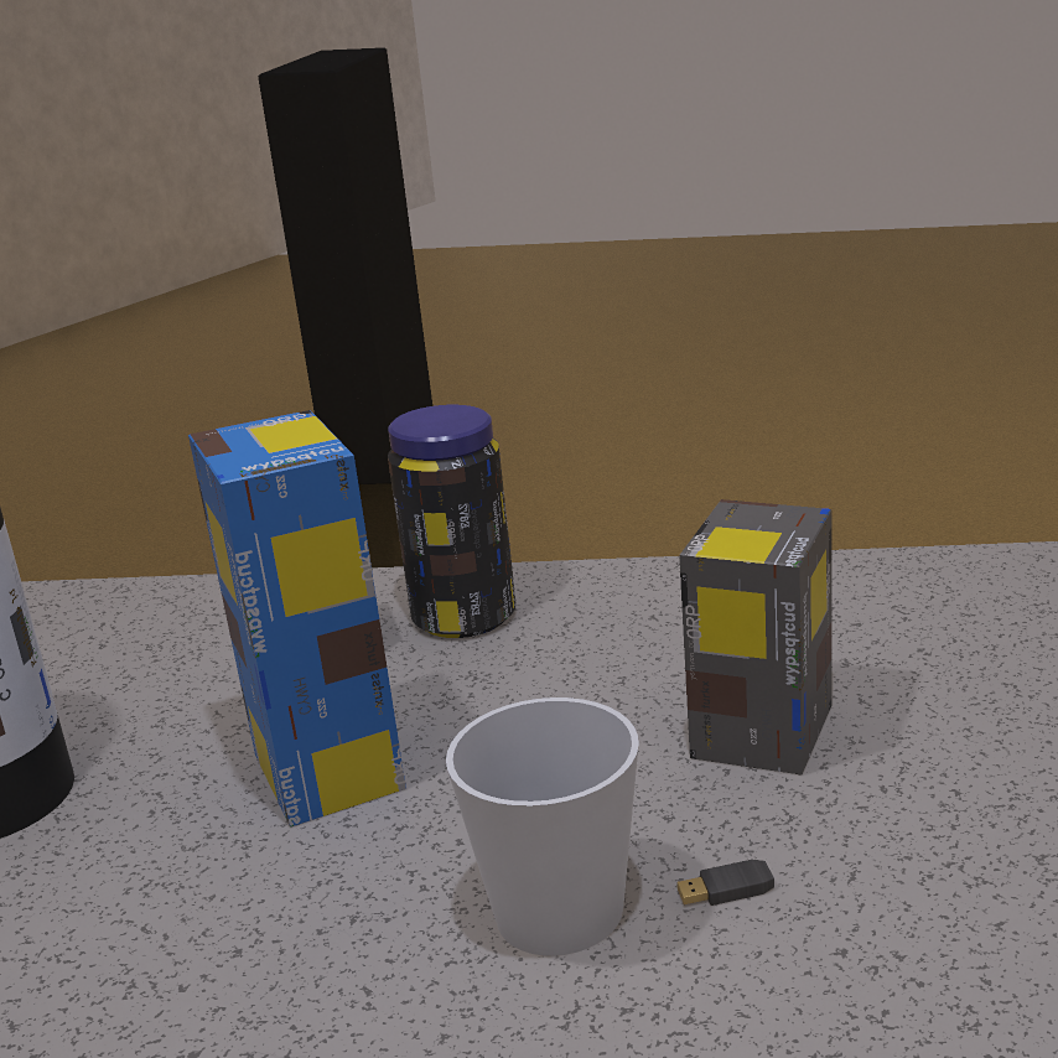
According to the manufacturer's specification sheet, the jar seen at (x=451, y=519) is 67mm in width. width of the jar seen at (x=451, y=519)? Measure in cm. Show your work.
Physical size = 6.7 cm (as stated)
No estimate is needed, so the answer is 6.7 cm.
